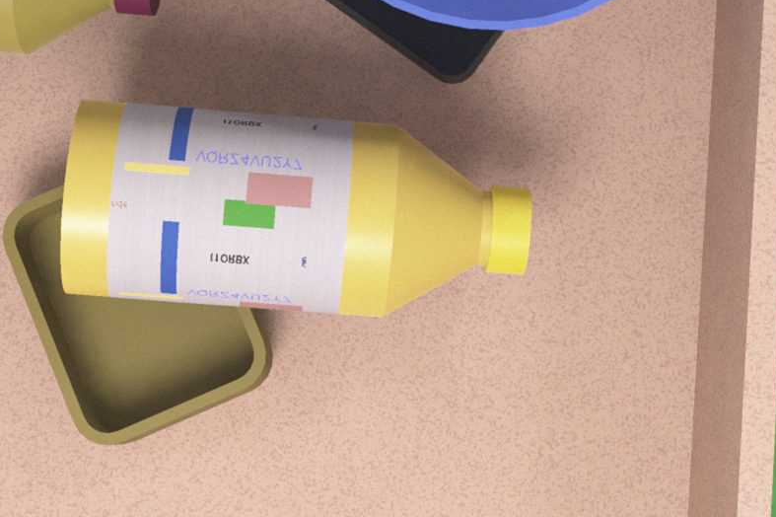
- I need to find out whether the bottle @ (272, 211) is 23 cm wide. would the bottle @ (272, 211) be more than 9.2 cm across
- No
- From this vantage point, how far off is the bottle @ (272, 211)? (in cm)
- That's 62.5 cm.
